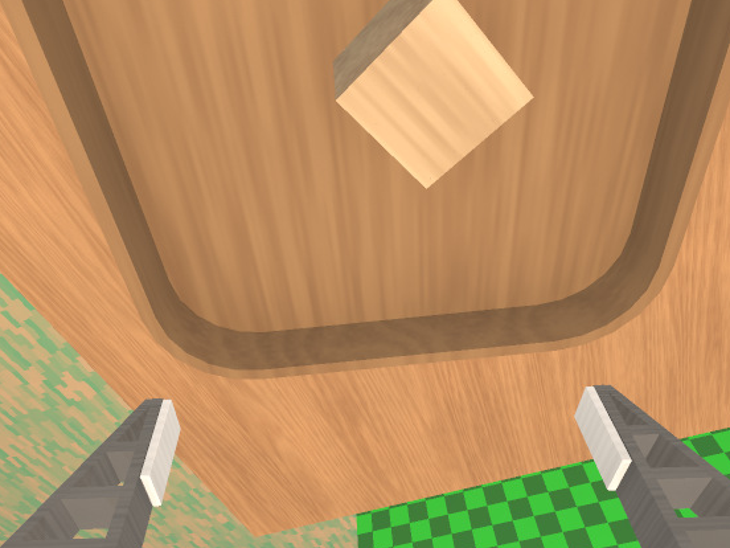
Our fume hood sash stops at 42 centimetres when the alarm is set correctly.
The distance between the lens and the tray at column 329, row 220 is 20 centimetres.
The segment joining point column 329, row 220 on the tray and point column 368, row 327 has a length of 5 centimetres.
